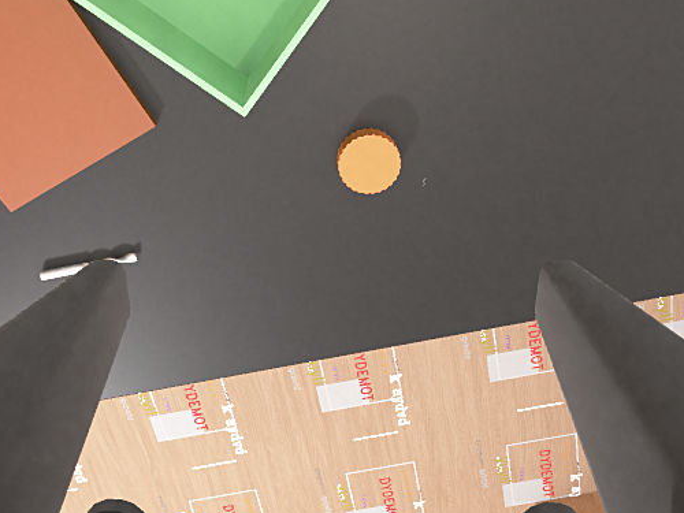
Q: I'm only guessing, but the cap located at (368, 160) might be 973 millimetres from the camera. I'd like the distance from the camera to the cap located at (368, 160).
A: roughly 451 millimetres
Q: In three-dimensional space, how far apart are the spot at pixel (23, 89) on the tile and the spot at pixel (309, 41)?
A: roughly 160 millimetres
